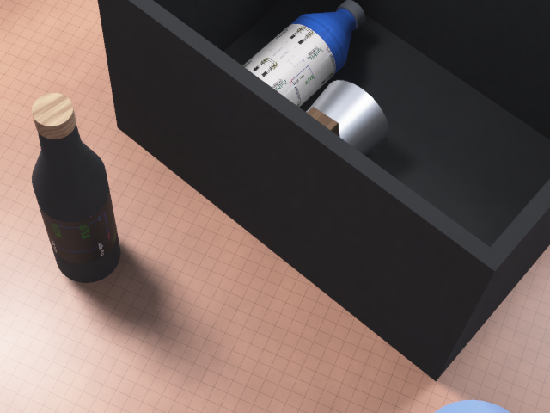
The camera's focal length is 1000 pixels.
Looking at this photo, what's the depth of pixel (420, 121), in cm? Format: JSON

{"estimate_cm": 102.2}

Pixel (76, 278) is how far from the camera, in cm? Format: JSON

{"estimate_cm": 91.1}

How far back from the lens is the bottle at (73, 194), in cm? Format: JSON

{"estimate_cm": 79.1}

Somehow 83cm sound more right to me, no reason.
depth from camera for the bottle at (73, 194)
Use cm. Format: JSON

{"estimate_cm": 79.1}

